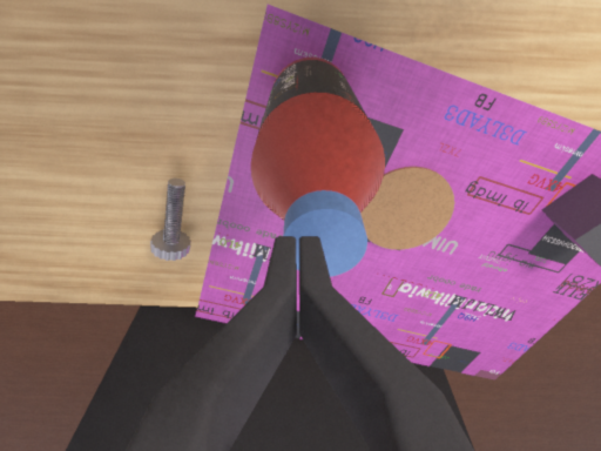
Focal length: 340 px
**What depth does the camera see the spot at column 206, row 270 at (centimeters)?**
39.5

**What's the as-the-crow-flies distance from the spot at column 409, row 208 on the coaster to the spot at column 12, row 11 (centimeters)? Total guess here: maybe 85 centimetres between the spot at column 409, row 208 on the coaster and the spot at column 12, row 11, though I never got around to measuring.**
36.3

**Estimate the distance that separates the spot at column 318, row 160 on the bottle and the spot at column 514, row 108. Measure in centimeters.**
24.6

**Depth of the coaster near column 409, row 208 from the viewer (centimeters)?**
34.5

